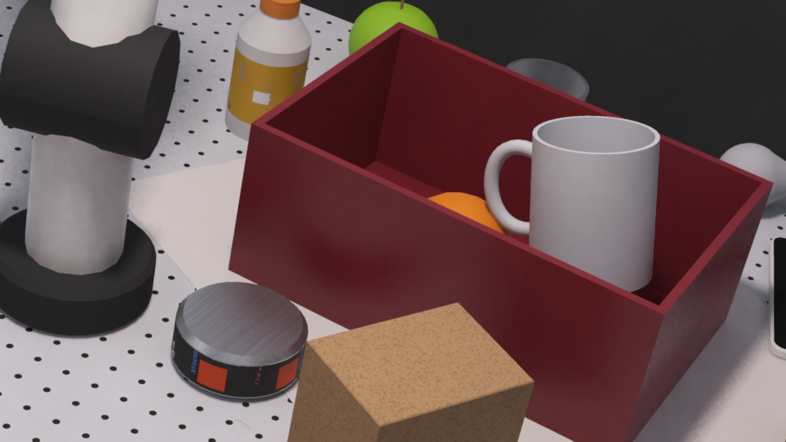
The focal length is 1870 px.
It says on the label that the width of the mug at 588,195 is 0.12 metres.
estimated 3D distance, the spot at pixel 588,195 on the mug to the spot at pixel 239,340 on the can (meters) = 0.24
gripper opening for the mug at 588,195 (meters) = 0.12
